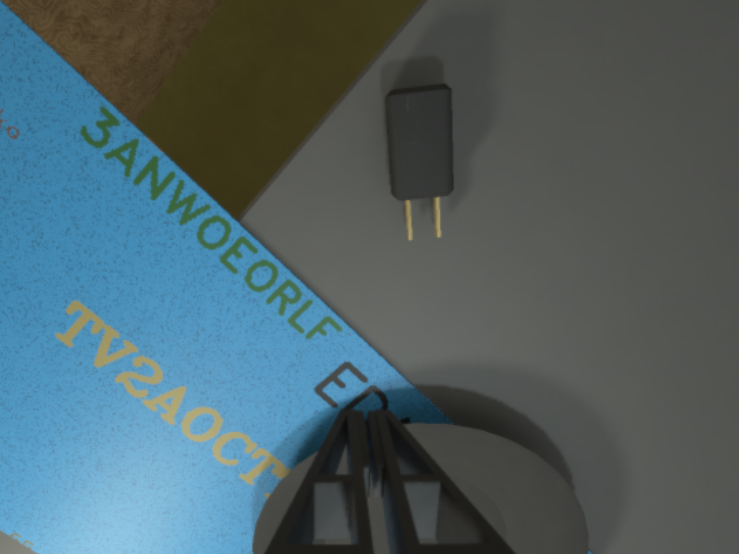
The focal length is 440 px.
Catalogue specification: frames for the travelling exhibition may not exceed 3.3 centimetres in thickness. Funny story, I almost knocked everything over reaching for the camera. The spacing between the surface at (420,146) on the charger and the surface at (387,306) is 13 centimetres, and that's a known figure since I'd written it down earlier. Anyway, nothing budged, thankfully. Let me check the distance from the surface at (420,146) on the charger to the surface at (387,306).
13 centimetres

